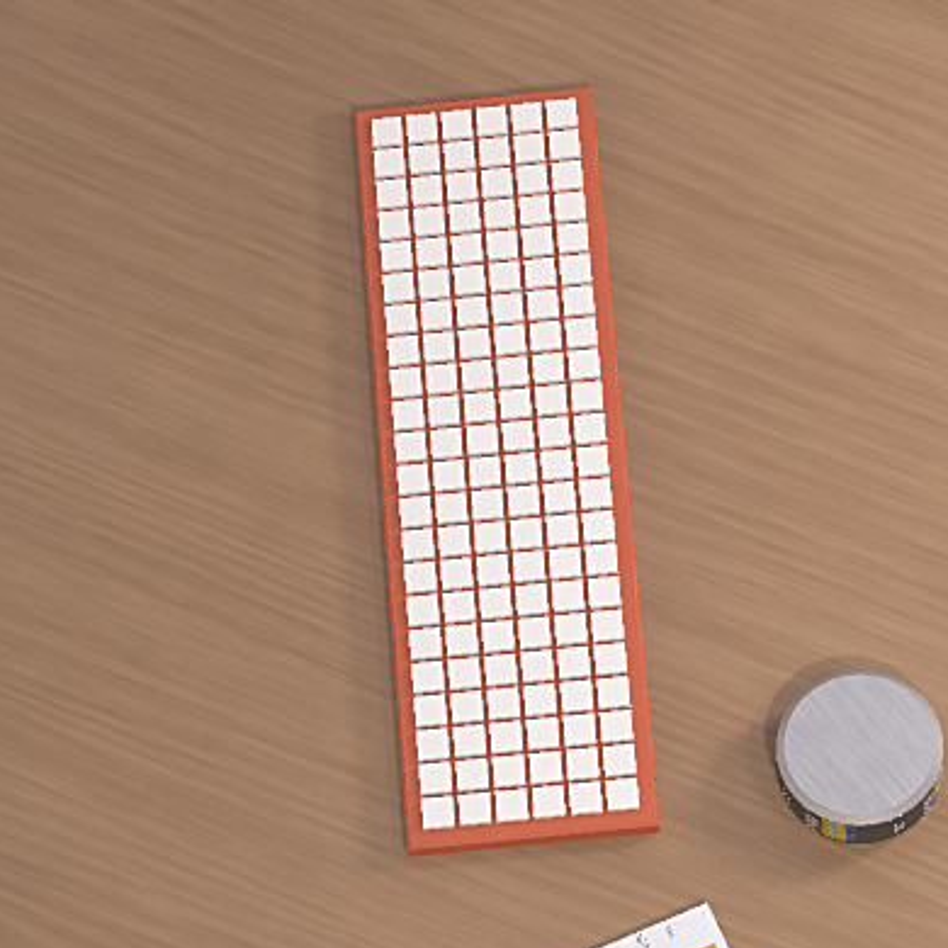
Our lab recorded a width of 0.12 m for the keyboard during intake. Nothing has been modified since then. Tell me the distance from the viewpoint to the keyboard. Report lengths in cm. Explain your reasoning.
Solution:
True size = 12.0 cm (your figure)
Opposite edges: (383, 482), (625, 460)
Size in pixels = sqrt((625 - 383)^2 + (482 - 460)^2) = 243 px
Focal length ≈ 4950 px
Depth = focal length * true size / size in pixels = 4950 * 12.0 / 243 = 244.4 cm
